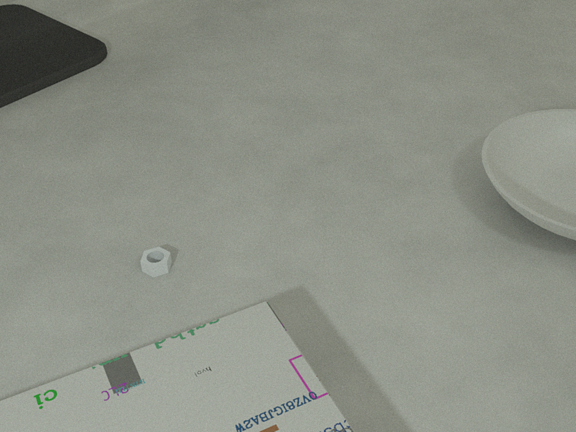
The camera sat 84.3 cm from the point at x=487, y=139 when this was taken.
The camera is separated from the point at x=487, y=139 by 84.3 cm.
